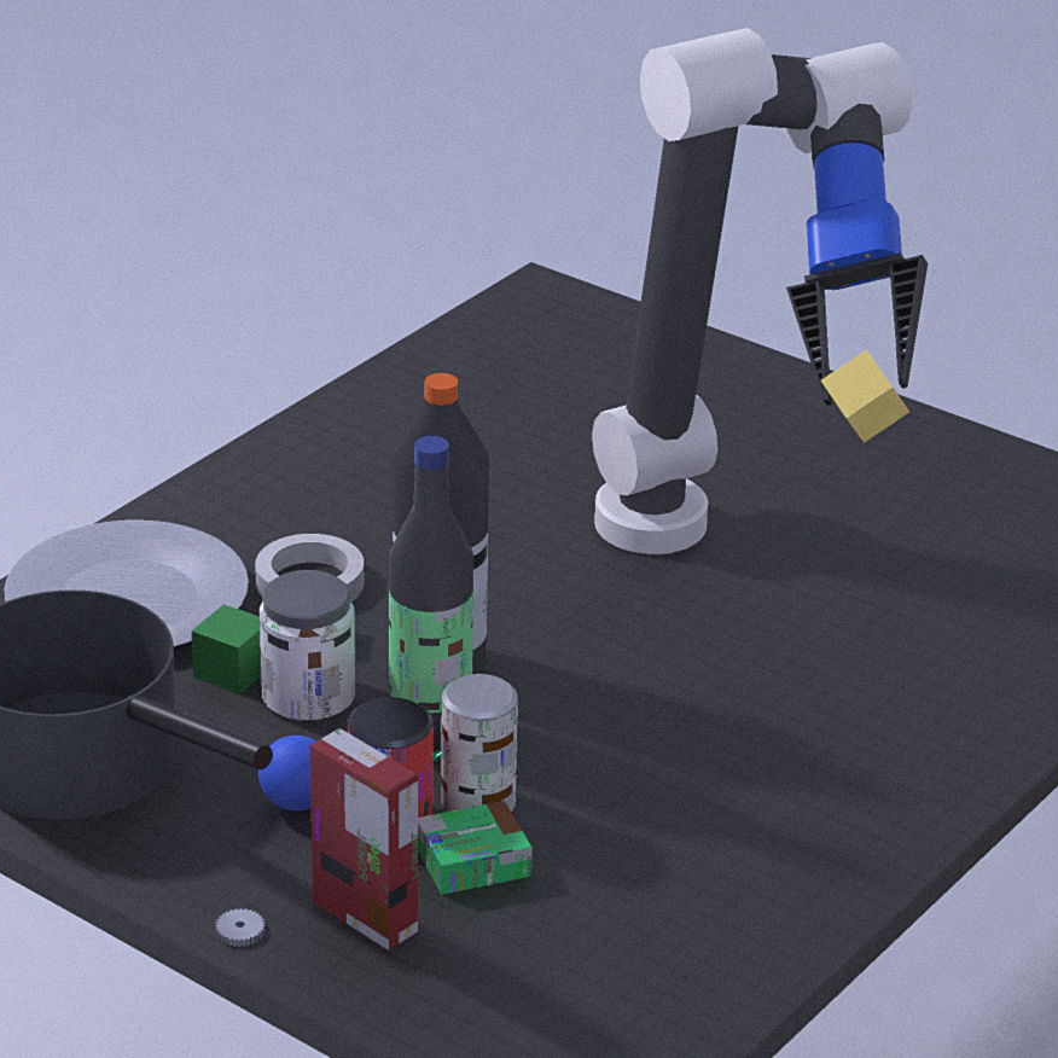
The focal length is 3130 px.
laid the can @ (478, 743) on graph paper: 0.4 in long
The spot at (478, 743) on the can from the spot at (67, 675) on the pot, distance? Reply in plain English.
It comes to 1.4 feet.

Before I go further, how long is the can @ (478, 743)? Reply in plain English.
0.4 in can't be right. It looks like about 0.4 feet.

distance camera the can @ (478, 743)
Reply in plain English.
The depth is 8.9 feet.

